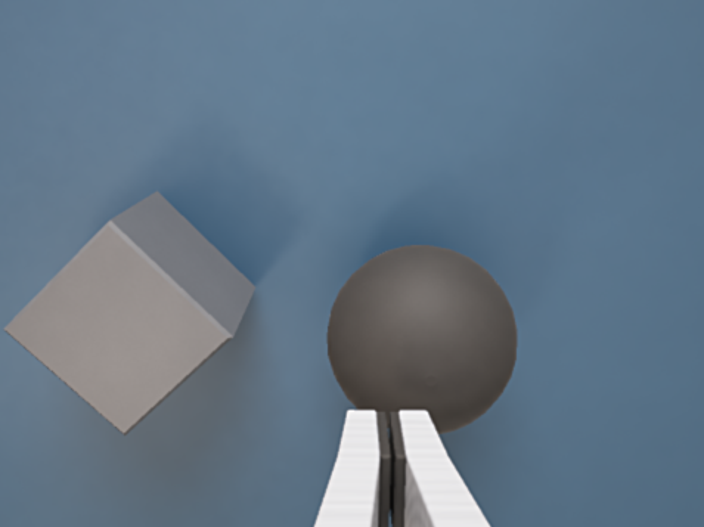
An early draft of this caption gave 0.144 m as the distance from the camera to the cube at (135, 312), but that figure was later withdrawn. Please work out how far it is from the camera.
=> 0.18 m.
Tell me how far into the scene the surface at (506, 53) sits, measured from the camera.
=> It's about 0.205 m away.
